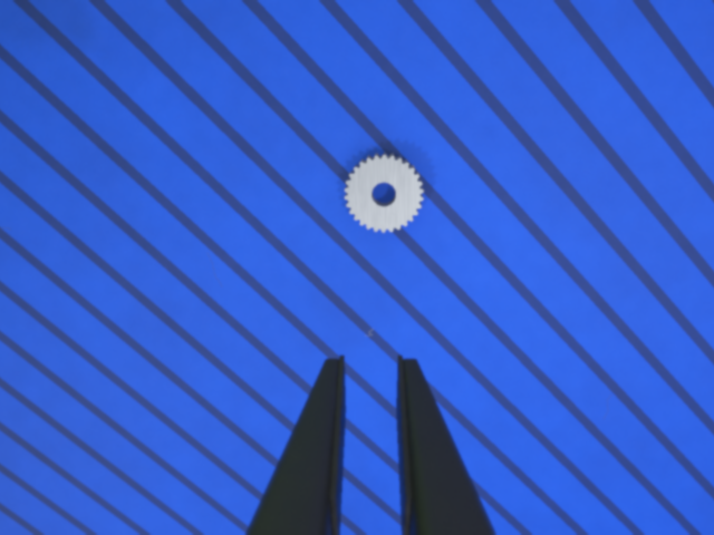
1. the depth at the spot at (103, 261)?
0.345 m
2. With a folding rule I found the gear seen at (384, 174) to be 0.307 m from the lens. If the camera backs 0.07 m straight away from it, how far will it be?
0.377 m
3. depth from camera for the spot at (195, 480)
0.39 m
